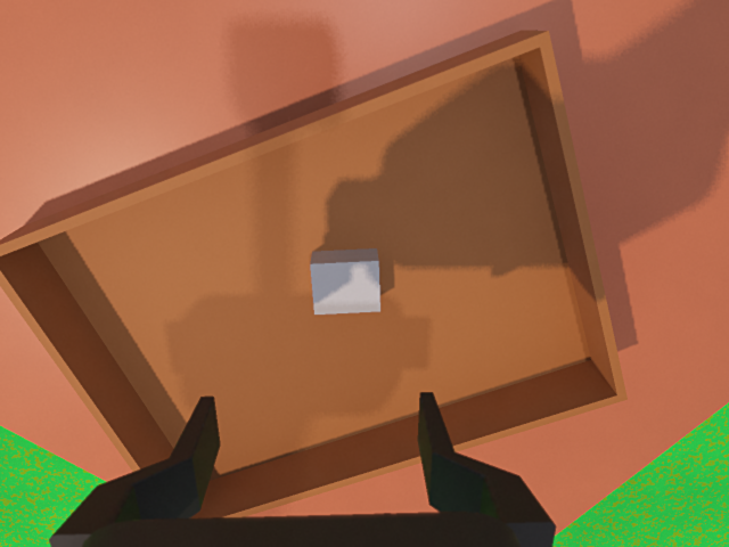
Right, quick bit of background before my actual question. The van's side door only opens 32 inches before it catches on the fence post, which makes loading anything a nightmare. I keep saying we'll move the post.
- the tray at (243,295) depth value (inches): 9
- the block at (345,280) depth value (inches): 9
